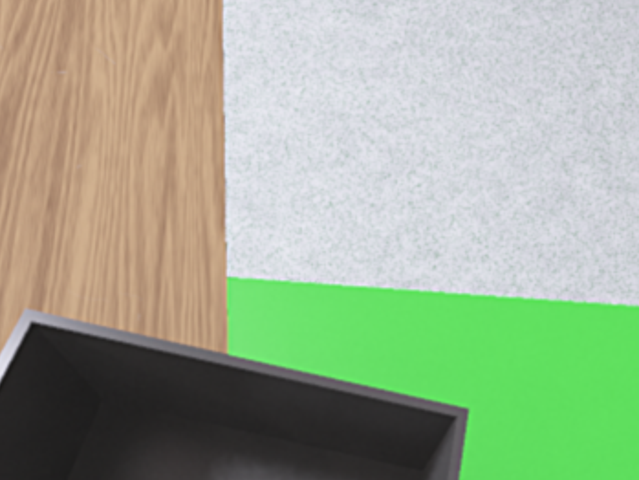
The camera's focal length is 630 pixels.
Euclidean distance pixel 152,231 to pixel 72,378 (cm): 6.6
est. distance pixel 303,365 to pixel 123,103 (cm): 12.3
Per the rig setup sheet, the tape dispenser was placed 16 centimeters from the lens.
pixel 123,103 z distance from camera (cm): 24.6
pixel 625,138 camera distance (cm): 147.5
